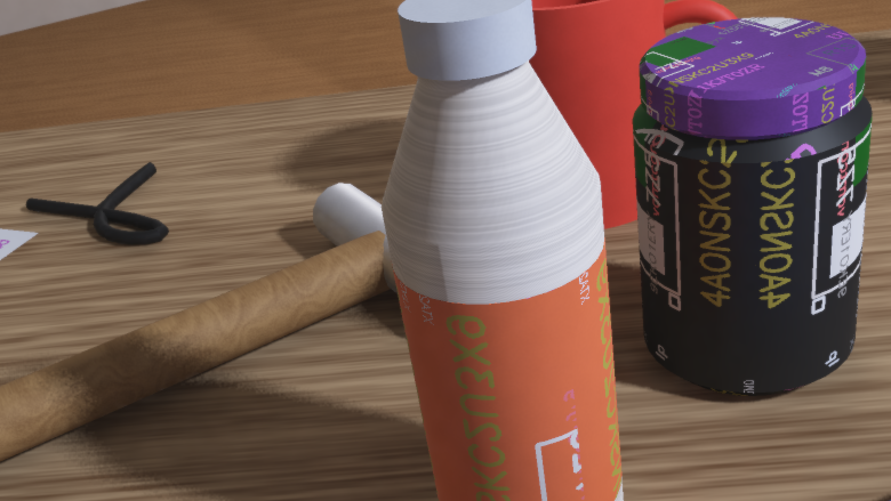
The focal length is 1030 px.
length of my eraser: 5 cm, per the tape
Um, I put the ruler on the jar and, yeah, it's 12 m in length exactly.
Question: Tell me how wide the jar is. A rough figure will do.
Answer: About 7 cm

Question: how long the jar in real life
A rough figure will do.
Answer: I think there's been a mix-up: it looks like 12 cm, not 12 m.

